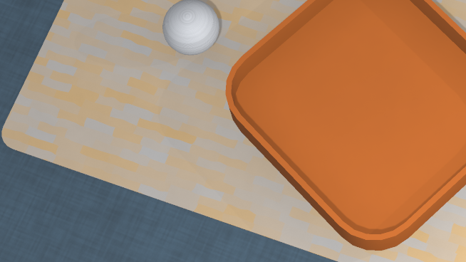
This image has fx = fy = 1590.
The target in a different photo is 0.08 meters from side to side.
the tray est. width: 0.22 meters
